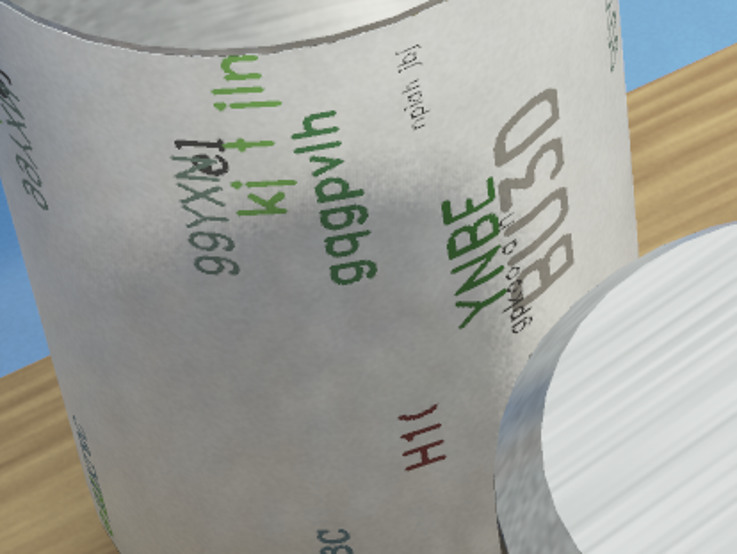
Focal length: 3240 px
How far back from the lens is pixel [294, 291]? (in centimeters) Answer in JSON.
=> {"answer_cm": 35.1}
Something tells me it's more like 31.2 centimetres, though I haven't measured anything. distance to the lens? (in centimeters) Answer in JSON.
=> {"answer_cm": 35.1}
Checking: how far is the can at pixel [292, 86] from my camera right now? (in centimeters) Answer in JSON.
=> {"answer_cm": 32.9}
